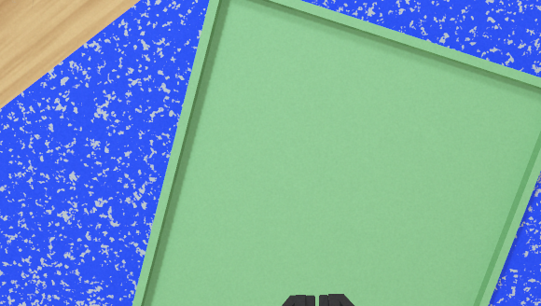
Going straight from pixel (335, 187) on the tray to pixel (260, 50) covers 113 millimetres.
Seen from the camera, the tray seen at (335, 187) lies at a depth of 348 millimetres.
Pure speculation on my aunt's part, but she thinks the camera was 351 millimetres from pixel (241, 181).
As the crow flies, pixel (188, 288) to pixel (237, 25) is 202 millimetres.
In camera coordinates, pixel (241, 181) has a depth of 353 millimetres.
